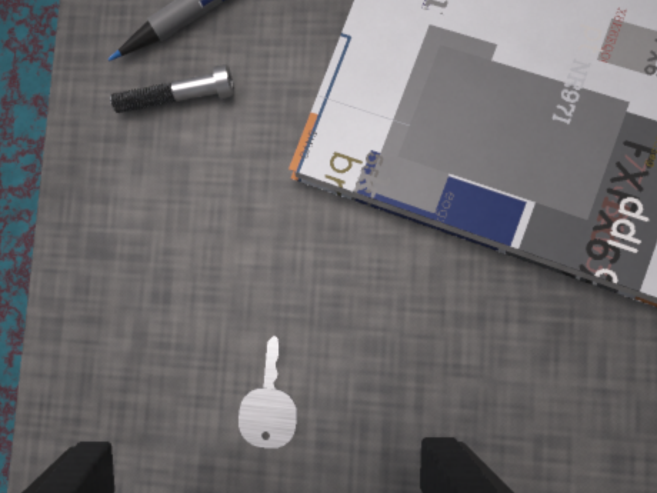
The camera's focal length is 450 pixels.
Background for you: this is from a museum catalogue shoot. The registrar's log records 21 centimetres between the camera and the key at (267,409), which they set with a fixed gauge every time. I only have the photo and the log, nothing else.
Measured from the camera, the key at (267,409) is 21 centimetres away.
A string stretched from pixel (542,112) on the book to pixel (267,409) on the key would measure 18.6 centimetres.
